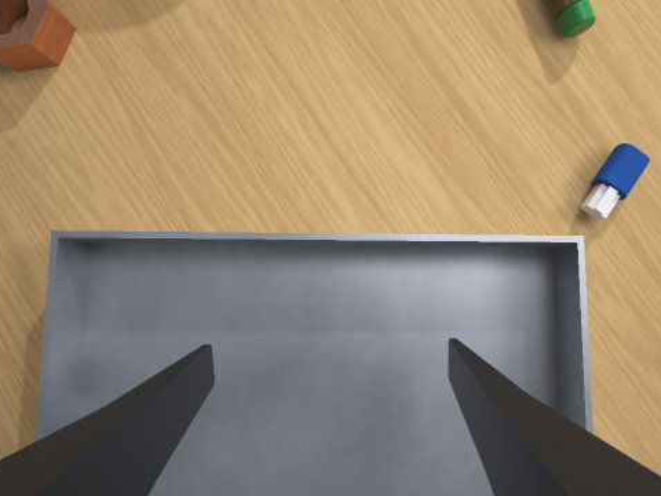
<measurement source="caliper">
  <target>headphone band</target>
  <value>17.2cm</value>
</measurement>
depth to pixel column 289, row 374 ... 20.6cm
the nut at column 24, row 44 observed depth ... 21cm
